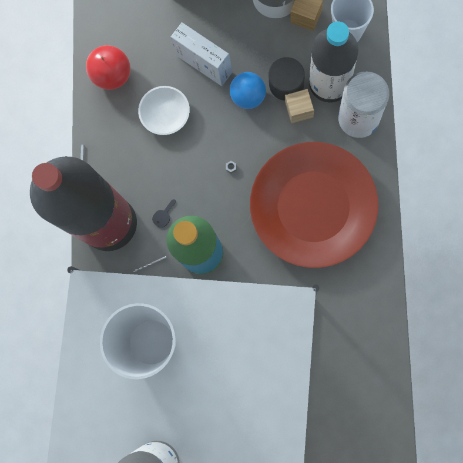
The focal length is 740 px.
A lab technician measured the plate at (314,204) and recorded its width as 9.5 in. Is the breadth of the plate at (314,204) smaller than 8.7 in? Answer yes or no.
no
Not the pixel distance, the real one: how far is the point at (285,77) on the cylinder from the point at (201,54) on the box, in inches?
It comes to 6.4 in.
